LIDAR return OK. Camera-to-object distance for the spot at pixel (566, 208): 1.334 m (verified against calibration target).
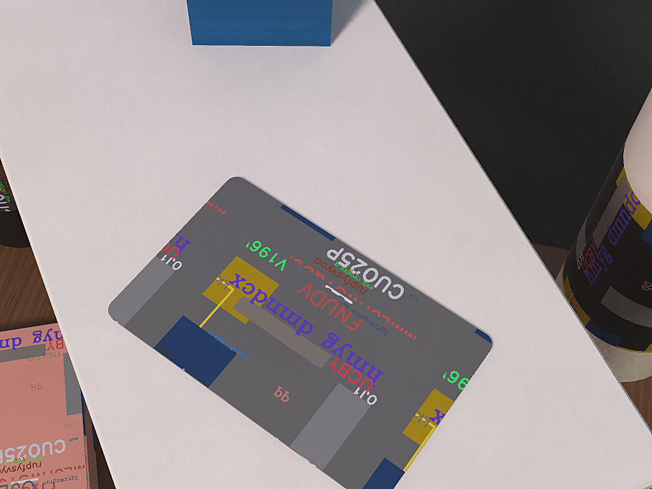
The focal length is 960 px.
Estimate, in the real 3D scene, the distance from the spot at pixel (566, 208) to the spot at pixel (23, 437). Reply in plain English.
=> A string stretched from the spot at pixel (566, 208) to the spot at pixel (23, 437) would measure 0.906 m.
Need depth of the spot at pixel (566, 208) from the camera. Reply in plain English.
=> The range from the camera to the spot at pixel (566, 208) is 1.334 m.
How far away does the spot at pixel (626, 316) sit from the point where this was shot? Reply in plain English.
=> The depth of the spot at pixel (626, 316) is 0.61 m.
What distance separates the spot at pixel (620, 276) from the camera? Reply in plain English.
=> Relative to the camera, the spot at pixel (620, 276) sits at a depth of 0.584 m.
